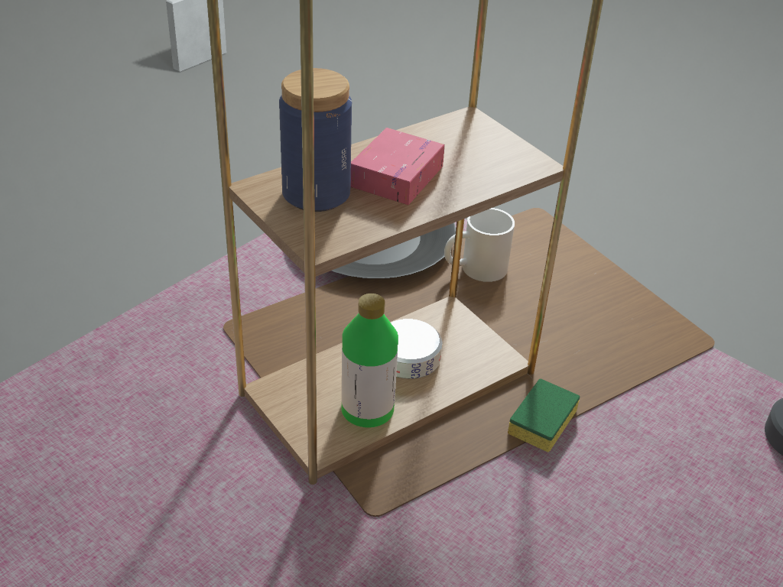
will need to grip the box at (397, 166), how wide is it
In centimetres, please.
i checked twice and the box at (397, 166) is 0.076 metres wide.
7.6 centimetres
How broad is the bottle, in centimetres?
about 5.9 centimetres
